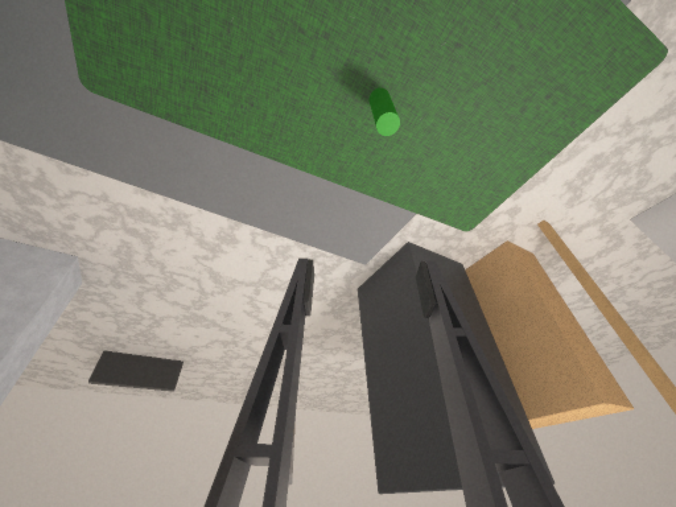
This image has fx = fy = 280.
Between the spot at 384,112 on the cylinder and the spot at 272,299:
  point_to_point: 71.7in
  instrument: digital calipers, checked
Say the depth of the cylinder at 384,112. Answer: around 12in
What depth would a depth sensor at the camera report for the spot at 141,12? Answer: around 11.3in
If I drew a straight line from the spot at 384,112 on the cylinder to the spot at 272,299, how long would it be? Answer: 71.7in
